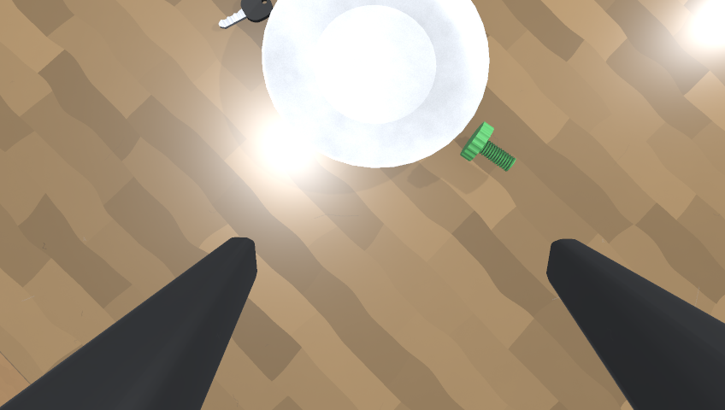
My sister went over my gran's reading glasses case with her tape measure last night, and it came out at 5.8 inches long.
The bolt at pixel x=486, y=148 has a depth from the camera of 12.5 inches.
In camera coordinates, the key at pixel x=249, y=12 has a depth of 13.2 inches.
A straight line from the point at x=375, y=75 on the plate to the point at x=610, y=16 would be 7.5 inches long.
